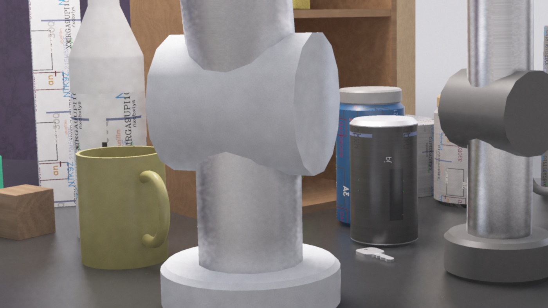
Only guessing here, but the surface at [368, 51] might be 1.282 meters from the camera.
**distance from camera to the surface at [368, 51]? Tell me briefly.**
The camera depth at the surface at [368, 51] is 1.147 meters.

